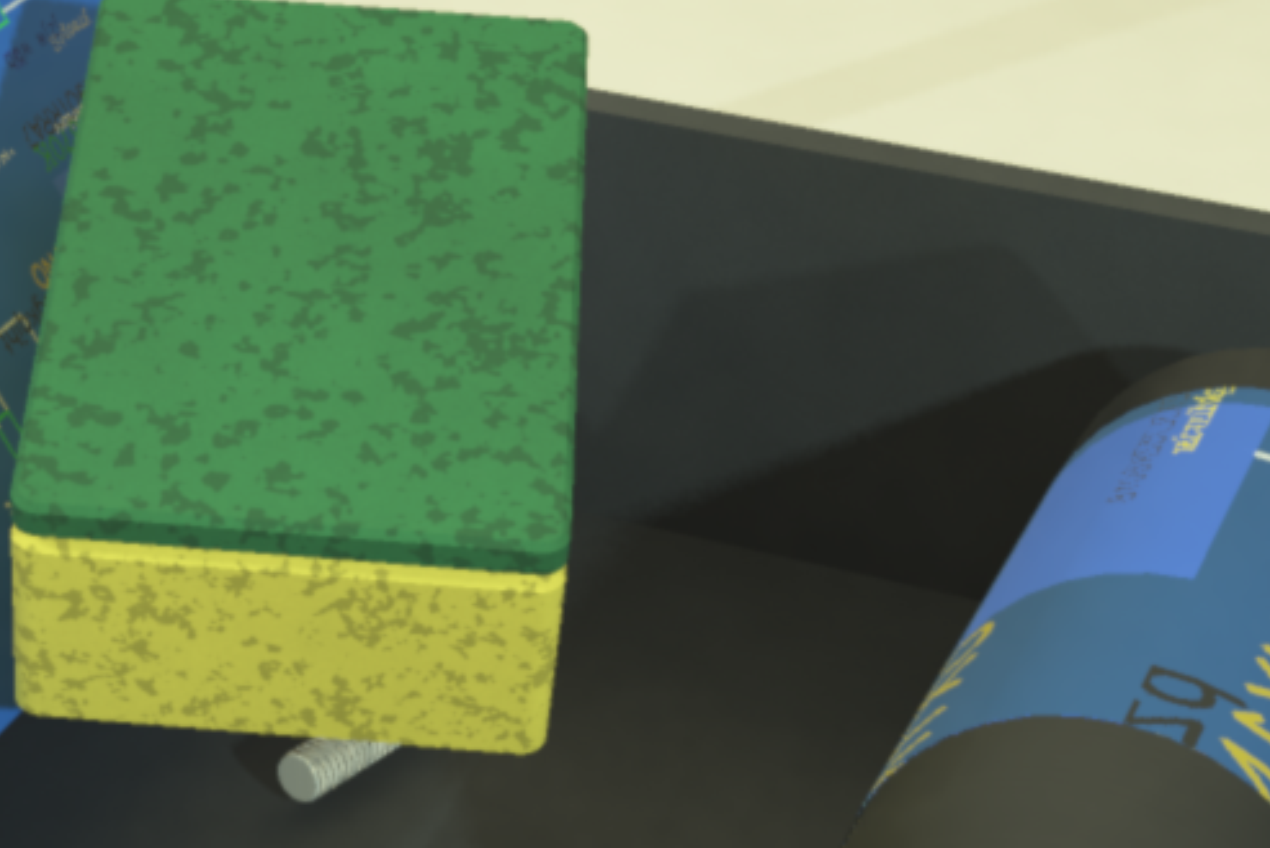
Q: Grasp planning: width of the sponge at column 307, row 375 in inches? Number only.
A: 2.7
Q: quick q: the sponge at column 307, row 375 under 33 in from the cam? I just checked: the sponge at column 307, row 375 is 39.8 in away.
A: no
